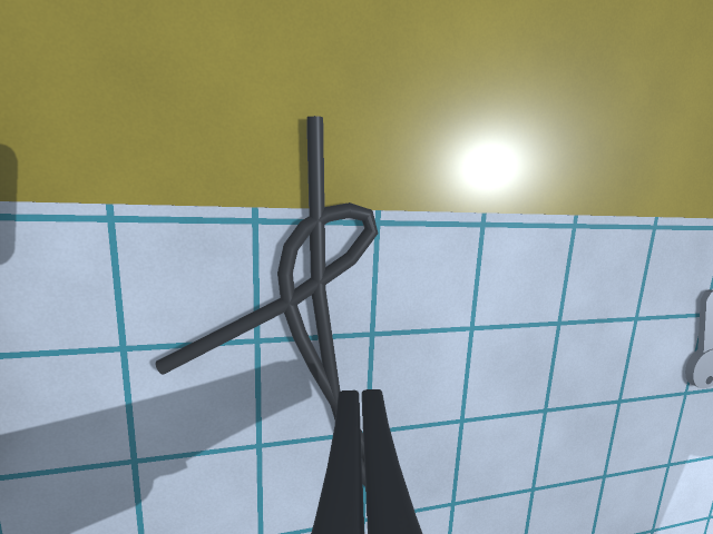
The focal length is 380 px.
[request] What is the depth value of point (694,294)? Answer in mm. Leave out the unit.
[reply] 156
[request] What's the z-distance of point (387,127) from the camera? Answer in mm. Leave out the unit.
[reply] 112
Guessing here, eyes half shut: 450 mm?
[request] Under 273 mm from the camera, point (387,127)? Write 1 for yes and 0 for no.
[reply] 1
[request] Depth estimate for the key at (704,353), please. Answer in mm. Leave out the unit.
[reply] 161
